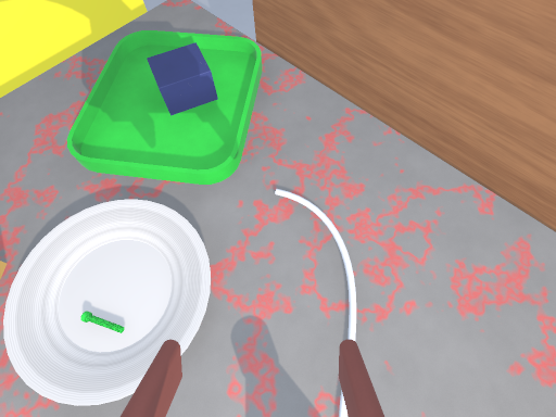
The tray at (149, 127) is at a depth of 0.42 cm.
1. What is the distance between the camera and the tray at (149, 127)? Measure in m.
0.42 cm can't be right. It looks like about 0.42 m.
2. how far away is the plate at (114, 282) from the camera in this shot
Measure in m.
0.33 m
